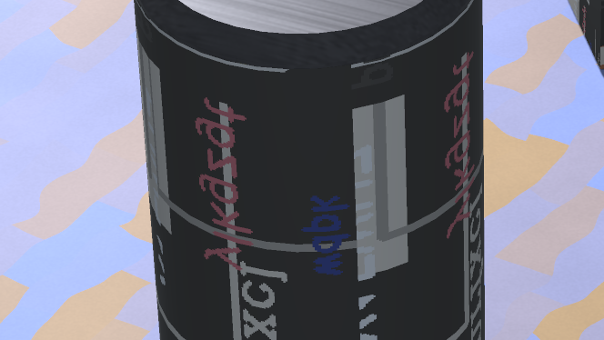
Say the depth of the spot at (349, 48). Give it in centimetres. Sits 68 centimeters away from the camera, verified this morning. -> That's 68 centimeters.
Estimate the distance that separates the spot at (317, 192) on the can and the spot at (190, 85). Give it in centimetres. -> Straight line: 3.2 centimeters.
